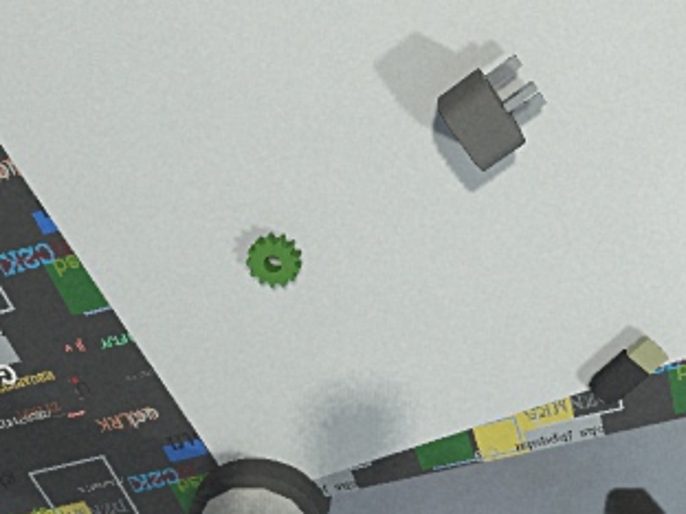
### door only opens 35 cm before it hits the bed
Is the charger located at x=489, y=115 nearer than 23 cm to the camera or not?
no

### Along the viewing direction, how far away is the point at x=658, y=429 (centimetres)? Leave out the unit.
150

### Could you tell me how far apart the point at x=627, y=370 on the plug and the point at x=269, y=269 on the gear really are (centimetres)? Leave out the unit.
21

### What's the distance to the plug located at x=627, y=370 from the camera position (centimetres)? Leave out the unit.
40

